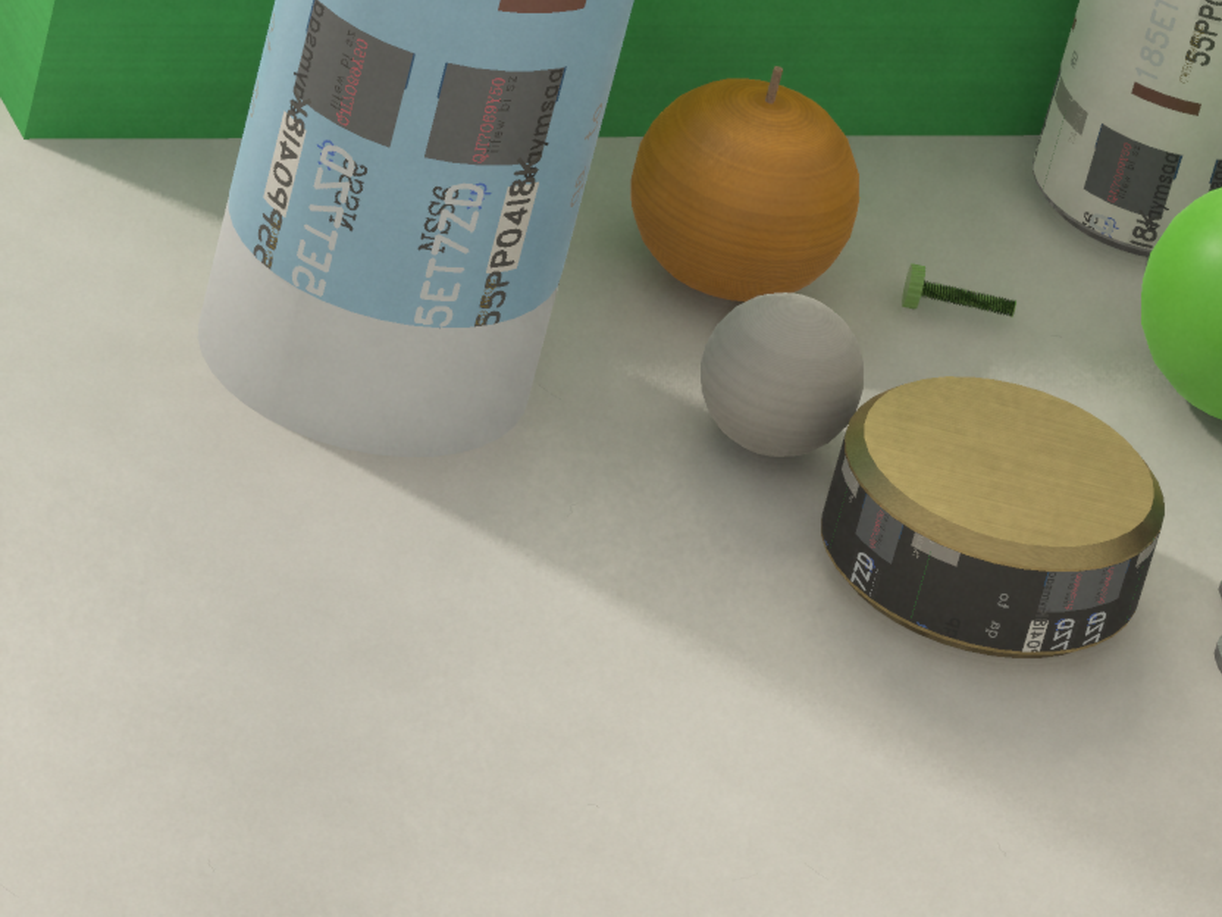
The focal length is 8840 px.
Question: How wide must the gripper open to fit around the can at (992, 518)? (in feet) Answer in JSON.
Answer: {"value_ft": 0.3}

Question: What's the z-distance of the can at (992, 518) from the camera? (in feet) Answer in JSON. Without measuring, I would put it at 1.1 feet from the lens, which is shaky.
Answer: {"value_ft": 7.4}

